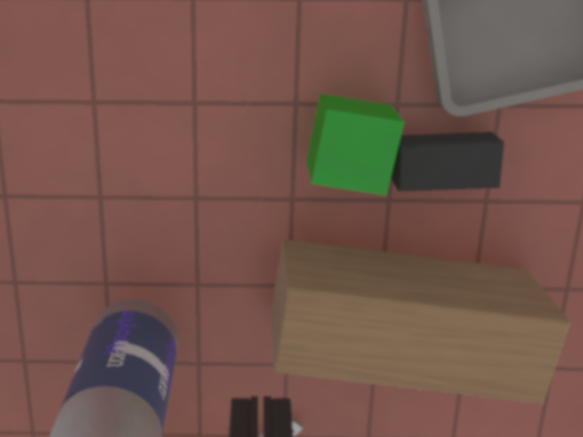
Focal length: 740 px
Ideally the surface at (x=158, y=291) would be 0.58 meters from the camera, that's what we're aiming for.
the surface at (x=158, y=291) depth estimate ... 0.455 meters
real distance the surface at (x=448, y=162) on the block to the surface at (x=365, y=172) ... 0.05 meters
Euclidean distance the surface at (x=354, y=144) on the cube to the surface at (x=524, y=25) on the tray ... 0.114 meters
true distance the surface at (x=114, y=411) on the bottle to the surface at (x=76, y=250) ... 0.125 meters
